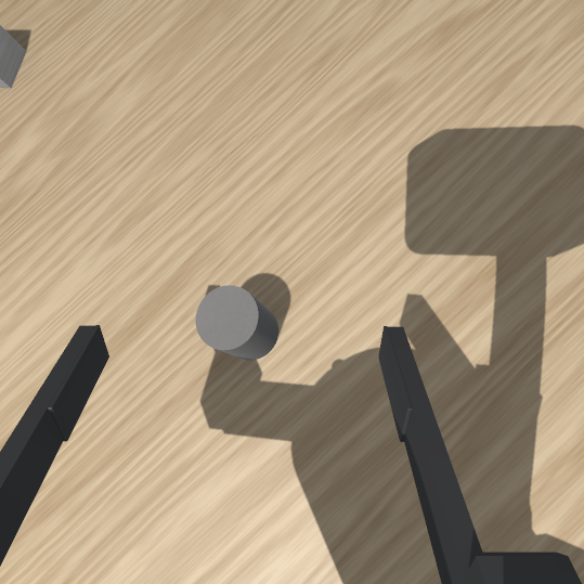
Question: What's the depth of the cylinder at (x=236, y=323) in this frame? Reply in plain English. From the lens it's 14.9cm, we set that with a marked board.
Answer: No need to estimate: it's 14.9cm.

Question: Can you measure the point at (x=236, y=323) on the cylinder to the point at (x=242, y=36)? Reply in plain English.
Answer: I get 16.2cm.

